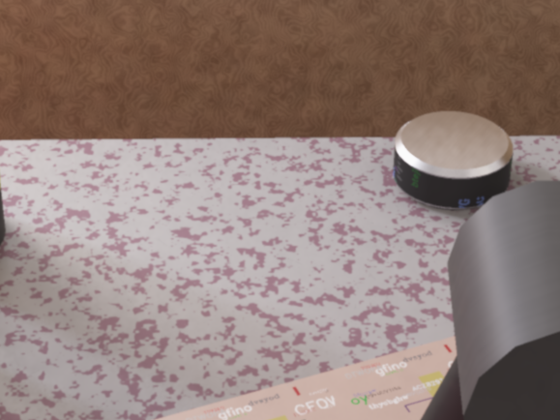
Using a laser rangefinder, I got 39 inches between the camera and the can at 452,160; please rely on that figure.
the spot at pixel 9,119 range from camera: 48.1 inches
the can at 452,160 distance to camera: 39 inches
